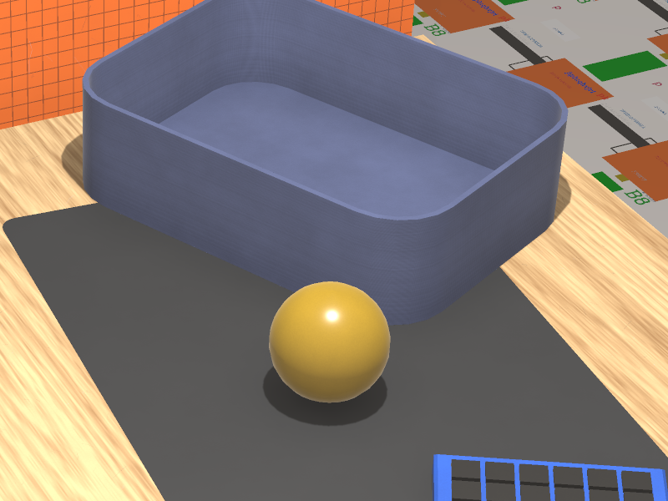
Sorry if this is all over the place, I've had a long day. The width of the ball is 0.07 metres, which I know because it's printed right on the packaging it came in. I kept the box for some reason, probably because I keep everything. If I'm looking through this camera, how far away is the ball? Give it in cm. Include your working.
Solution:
Real size ≈ 7.0 cm, as given
Endpoints: (269, 341), (389, 341)
Size in pixels = 389 − 269 = 120 px
Focal length ≈ 2410 px
Distance = focal length × real size ÷ size in pixels = 2410 × 7.0 ÷ 120 = 140.6 cm
